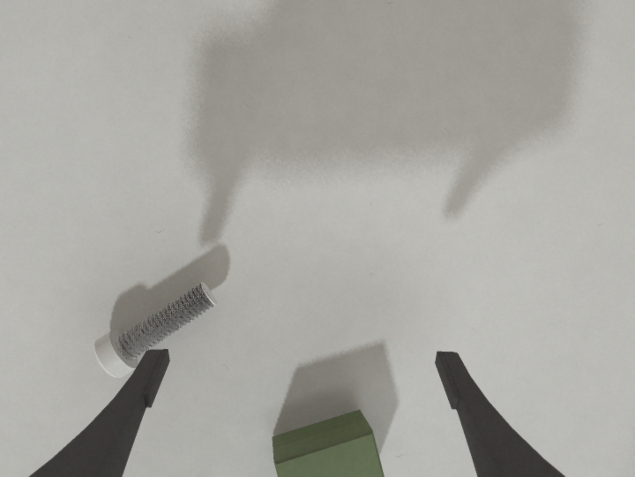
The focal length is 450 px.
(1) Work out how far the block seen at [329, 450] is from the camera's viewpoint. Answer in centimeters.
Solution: roughly 18 cm
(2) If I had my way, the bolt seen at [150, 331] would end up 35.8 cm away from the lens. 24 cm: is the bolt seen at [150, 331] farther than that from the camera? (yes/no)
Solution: no
